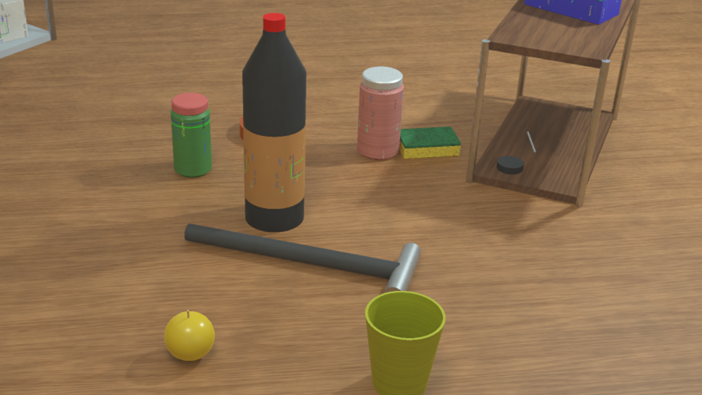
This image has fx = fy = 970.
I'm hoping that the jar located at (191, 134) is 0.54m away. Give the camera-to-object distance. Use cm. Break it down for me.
Real span ≈ 13.3 cm
Endpoints: (189, 92), (192, 177)
Span in pixels = √((192 − 189)² + (177 − 92)²) = 85 px
Distance from the camera = focal length × real span ÷ span in pixels = 970 × 13.3 ÷ 85 = 151.8 cm
